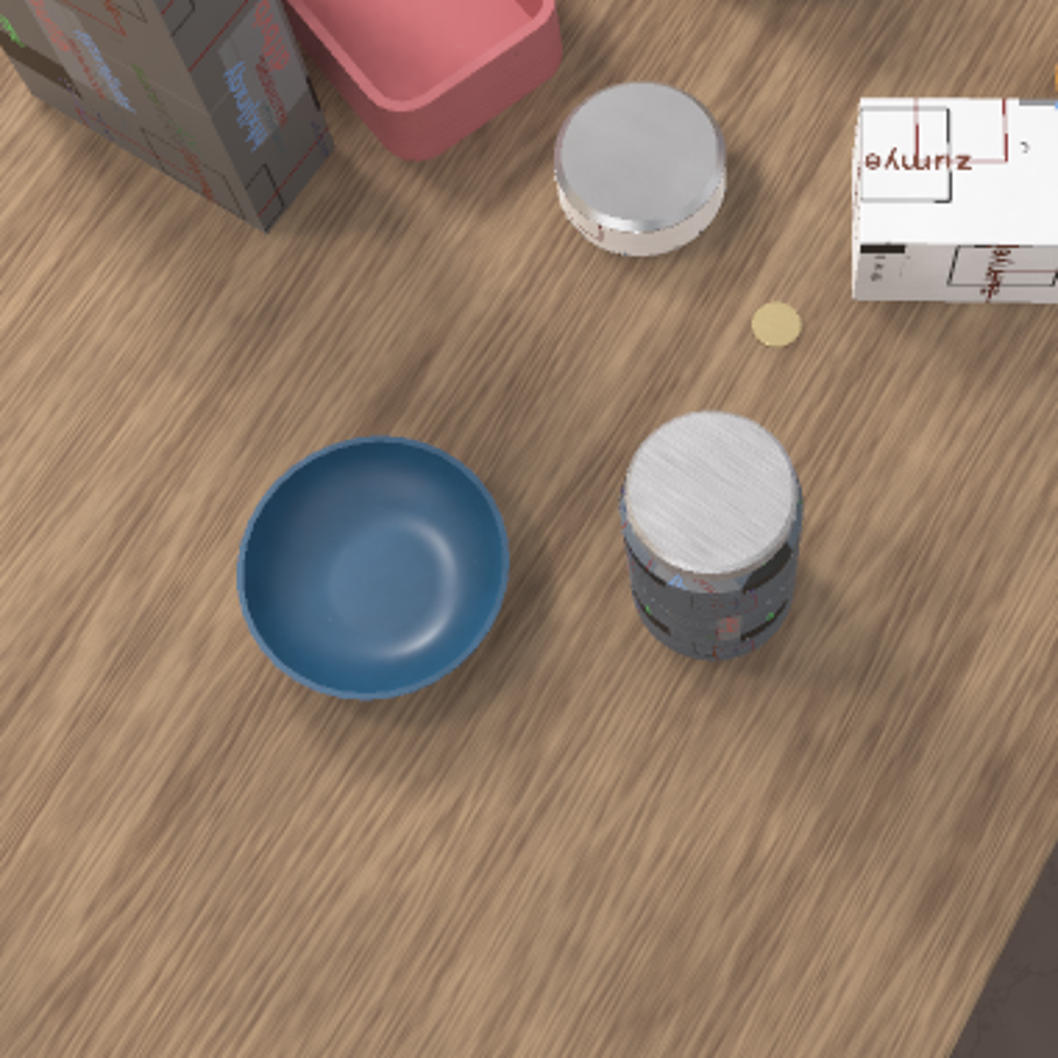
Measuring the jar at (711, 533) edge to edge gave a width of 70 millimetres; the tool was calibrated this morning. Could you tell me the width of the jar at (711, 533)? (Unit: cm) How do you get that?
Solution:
Physical size ≈ 7.0 cm (as stated)
No estimate is needed, so the answer is 7.0 cm.
